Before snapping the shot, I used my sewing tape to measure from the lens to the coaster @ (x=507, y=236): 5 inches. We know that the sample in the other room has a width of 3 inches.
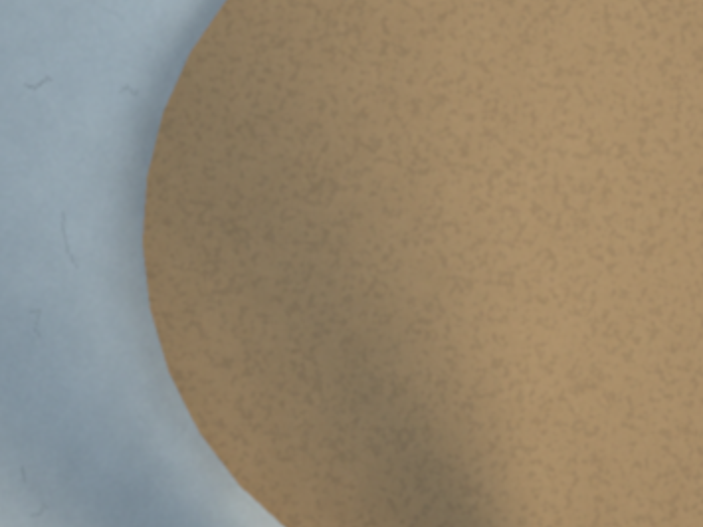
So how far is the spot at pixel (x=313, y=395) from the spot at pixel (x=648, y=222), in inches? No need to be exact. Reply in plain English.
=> As the crow flies, the spot at pixel (x=313, y=395) to the spot at pixel (x=648, y=222) is 2 inches.
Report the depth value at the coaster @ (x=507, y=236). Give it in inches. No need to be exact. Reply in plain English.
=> The distance from the camera to the coaster @ (x=507, y=236) is 5 inches.
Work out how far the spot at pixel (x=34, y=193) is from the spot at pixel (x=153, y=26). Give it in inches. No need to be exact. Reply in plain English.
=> As the crow flies, the spot at pixel (x=34, y=193) to the spot at pixel (x=153, y=26) is 1 inch.
